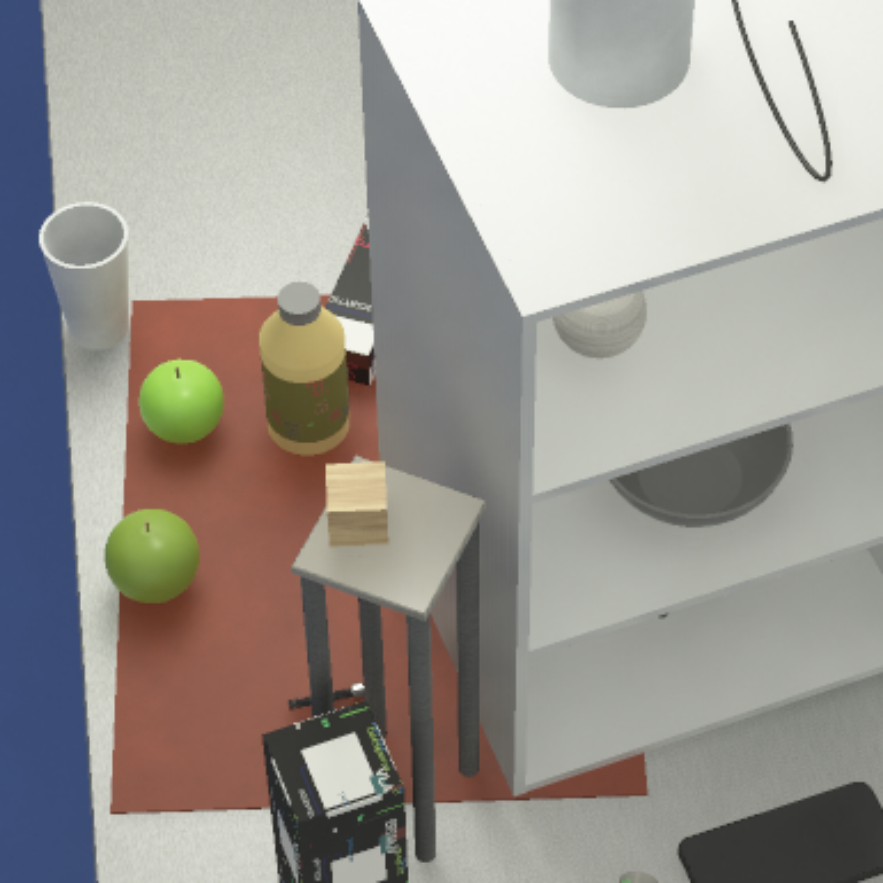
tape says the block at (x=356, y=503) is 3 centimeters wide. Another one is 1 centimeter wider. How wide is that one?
4 centimeters

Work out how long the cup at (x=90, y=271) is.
Roughly 10 centimeters

